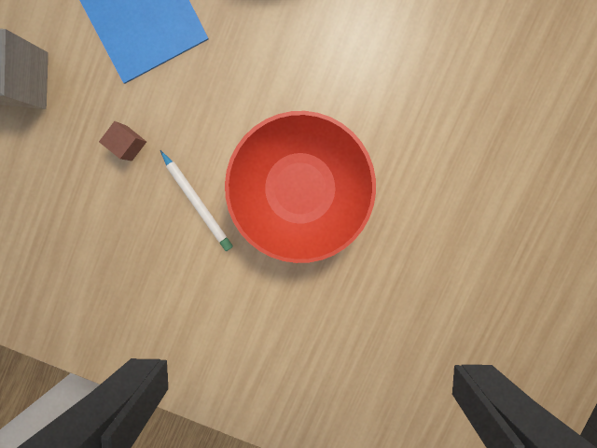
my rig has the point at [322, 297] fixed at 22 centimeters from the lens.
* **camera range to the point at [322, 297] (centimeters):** 22
